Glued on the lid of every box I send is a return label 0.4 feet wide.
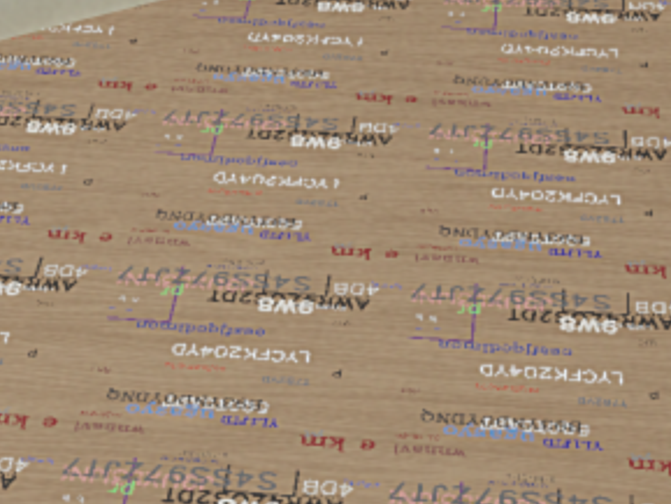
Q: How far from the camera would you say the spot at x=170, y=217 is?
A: 8.8 feet
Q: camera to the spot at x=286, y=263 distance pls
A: 8.6 feet
